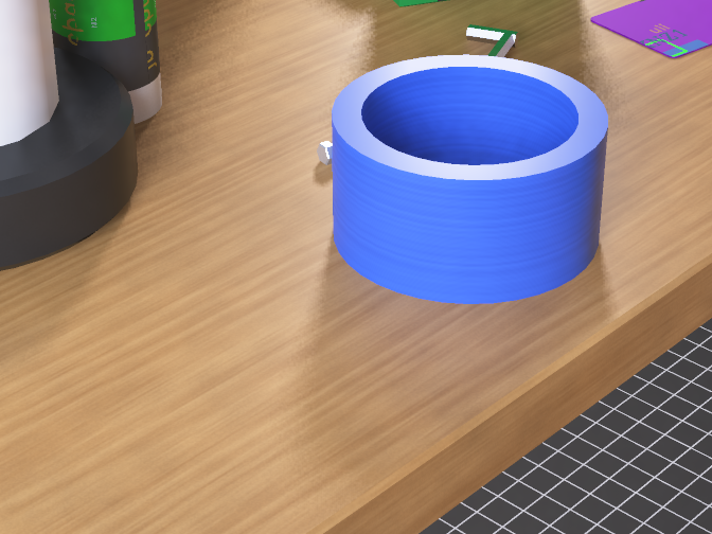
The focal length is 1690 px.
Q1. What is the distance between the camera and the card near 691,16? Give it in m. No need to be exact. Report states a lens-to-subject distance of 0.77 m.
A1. 0.77

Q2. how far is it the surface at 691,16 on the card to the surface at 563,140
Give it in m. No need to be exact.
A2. 0.2

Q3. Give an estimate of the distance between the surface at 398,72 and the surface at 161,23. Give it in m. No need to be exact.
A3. 0.19

